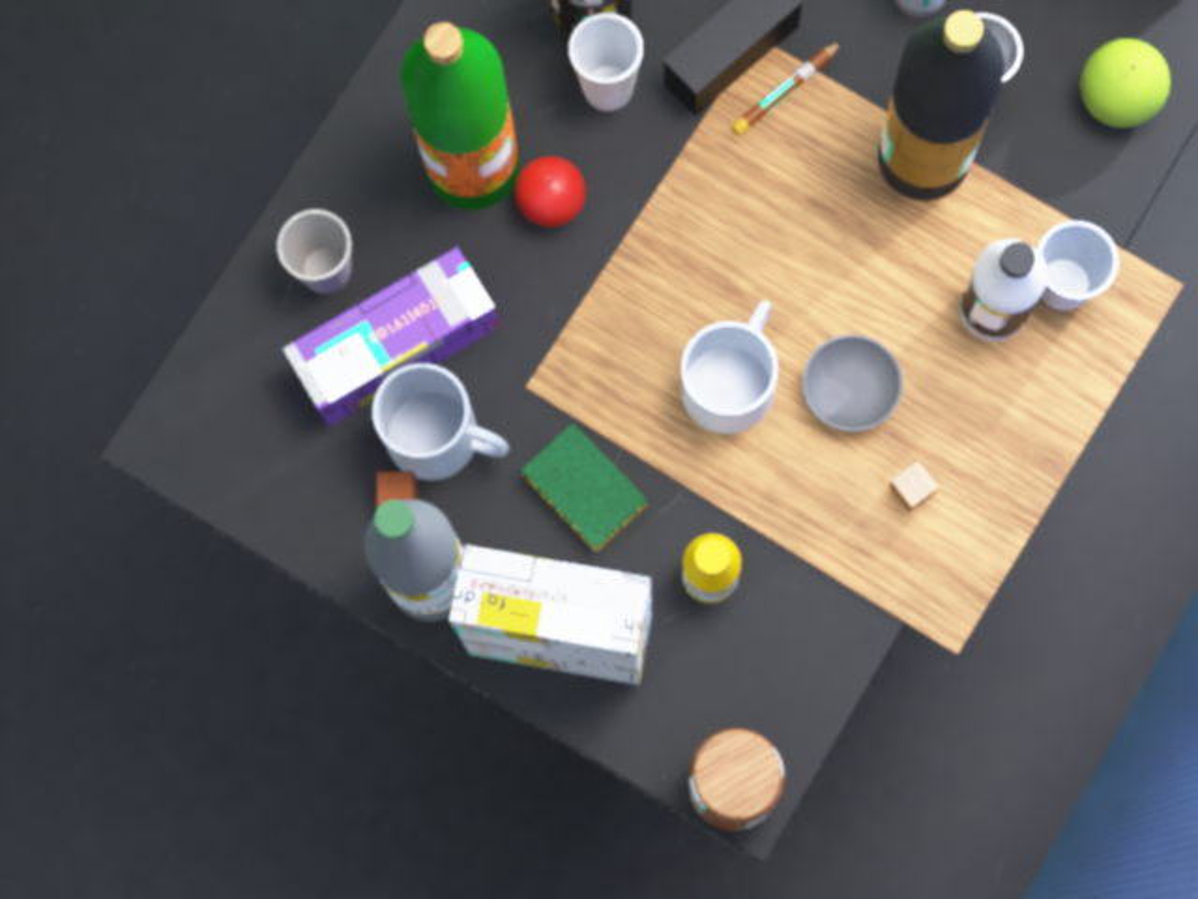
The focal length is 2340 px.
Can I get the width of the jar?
0.08 metres

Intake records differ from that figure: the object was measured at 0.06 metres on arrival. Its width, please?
0.06 metres

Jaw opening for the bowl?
0.07 metres

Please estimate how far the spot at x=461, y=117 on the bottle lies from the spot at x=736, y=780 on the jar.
0.46 metres

